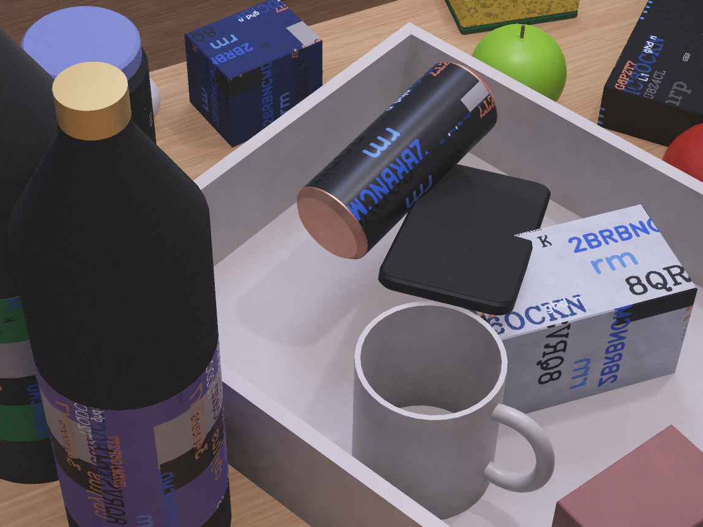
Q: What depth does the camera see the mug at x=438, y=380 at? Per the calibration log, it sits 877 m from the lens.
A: It looks closer to 877 millimeters, so I'd double-check that 877 m.
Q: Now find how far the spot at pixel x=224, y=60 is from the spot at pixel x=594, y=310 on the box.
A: 317 millimeters.
